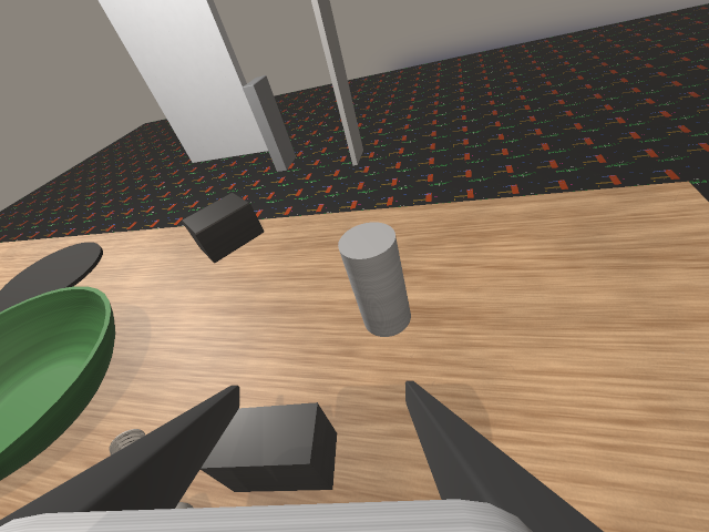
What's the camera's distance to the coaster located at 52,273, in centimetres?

Approximately 35.3 cm.

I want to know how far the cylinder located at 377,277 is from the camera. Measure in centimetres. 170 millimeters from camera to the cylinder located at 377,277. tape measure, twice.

17 cm.

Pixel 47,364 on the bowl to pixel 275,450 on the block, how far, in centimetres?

Approximately 22.6 cm.

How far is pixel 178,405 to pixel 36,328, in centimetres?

Approximately 14.9 cm.

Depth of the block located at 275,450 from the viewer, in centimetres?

Approximately 13.5 cm.

